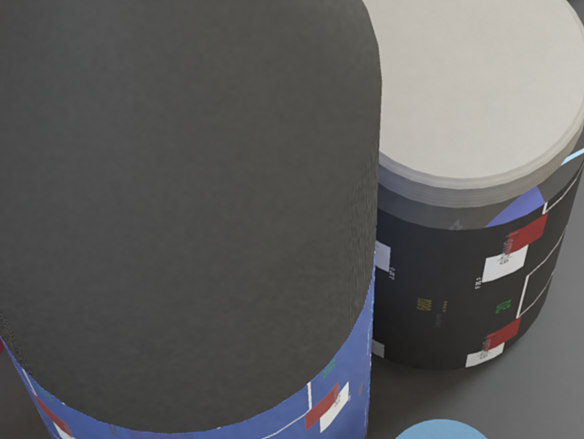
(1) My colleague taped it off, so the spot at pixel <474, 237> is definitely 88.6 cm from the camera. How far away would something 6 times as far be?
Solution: It works out to 531.6 cm.
